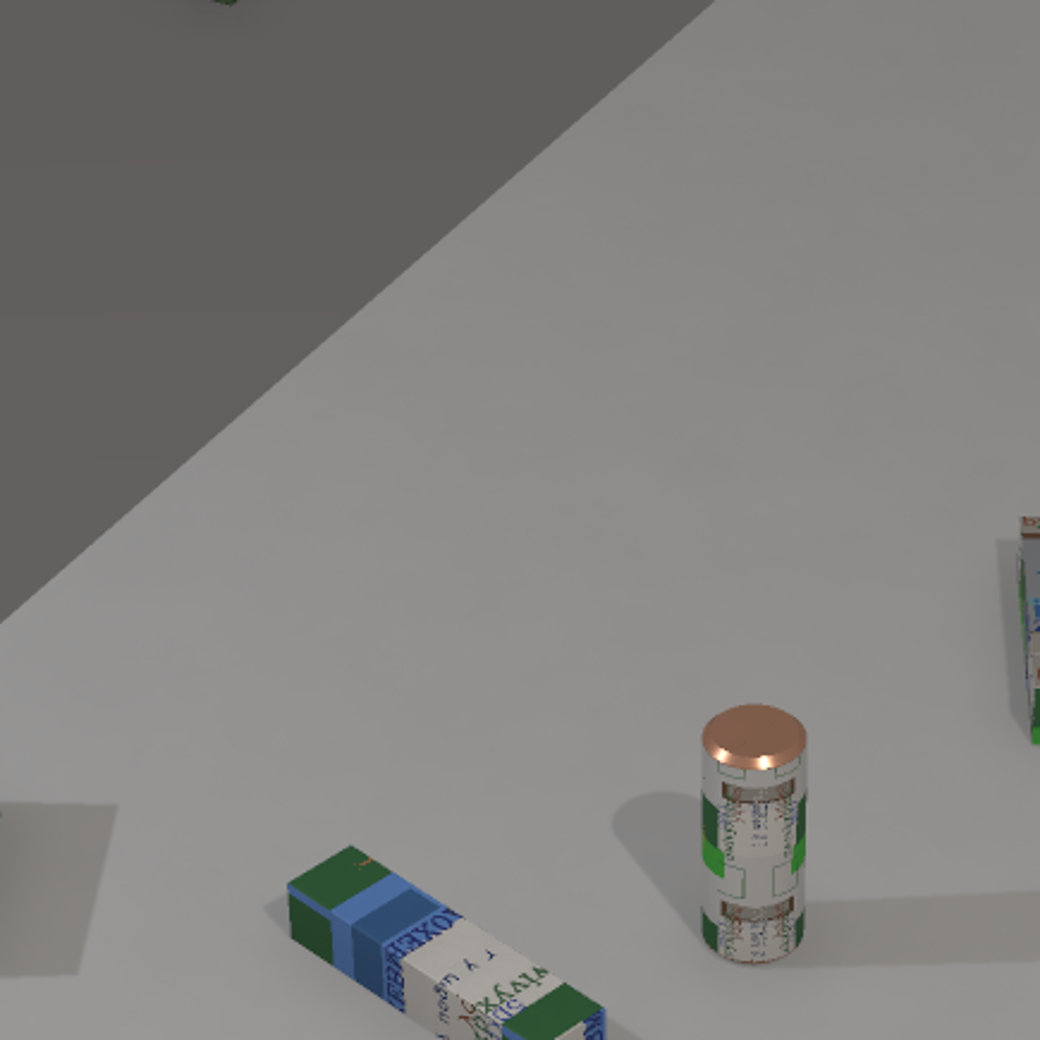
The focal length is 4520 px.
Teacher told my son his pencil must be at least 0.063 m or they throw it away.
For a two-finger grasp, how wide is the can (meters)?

Somewhere near 0.05 m.

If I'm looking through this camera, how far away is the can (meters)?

About 2.28 m.

